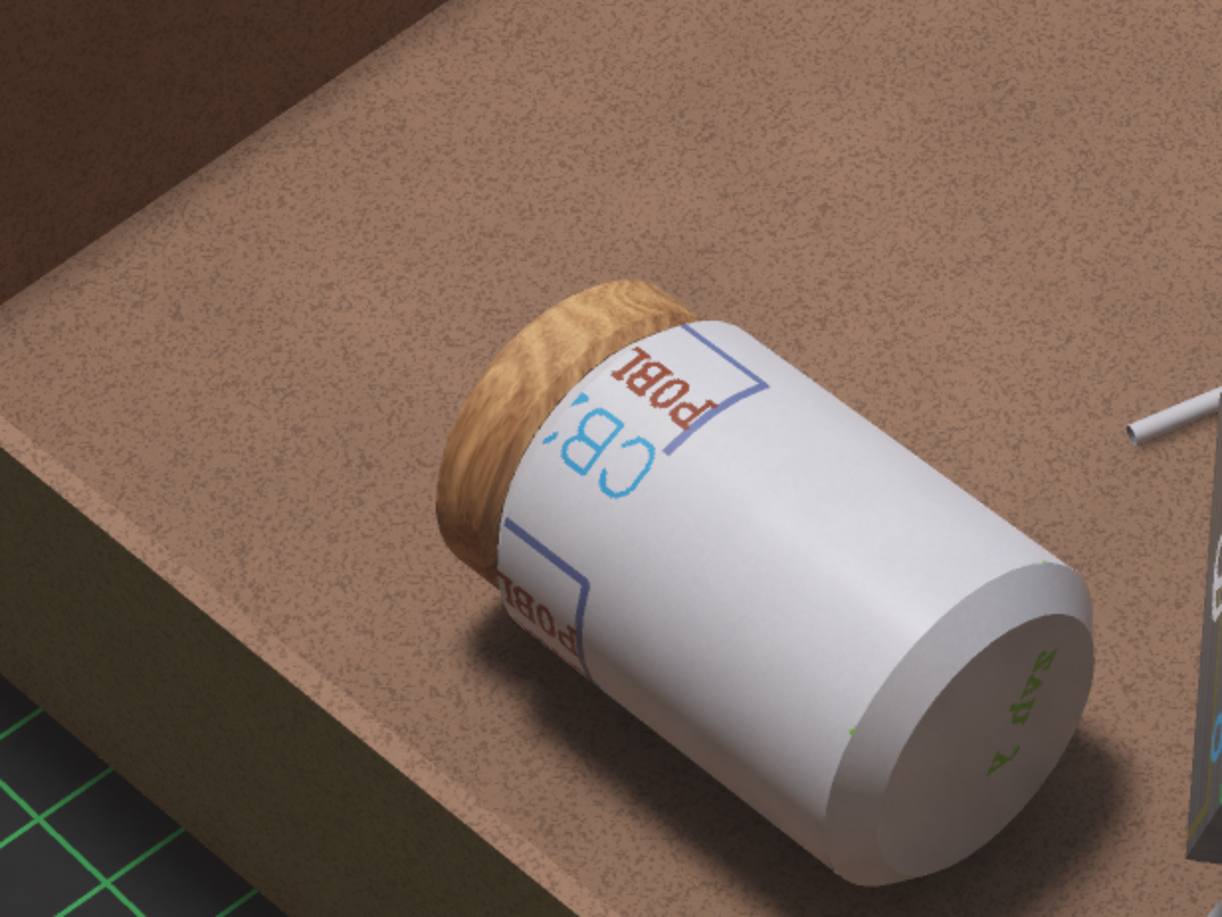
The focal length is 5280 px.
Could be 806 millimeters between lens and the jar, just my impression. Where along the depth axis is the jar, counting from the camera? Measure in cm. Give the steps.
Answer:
Real size ≈ 11.5 cm
Endpoints: (482, 378), (1041, 784)
Apparent size = sqrt((1041 - 482)^2 + (784 - 378)^2) = 691 px
Distance from the camera = focal length * real size / apparent size = 5280 * 11.5 / 691 = 87.9 cm
